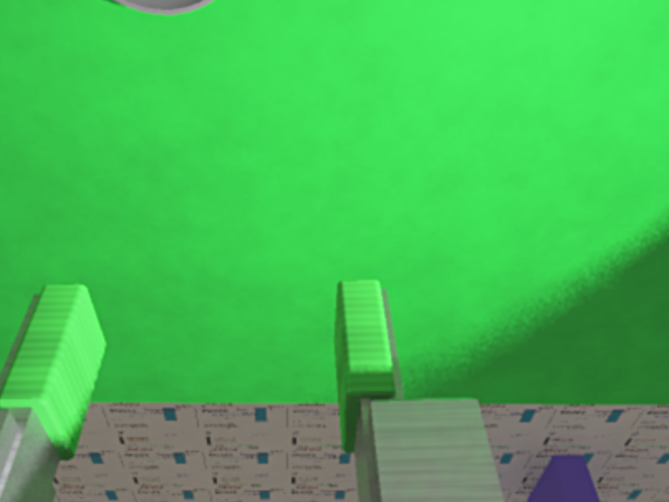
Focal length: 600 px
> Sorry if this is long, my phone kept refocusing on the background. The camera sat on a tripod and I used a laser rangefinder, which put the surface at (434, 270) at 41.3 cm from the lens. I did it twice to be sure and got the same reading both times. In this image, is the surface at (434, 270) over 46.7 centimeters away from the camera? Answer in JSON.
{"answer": false}
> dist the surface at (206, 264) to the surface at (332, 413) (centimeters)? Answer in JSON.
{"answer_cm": 136.6}
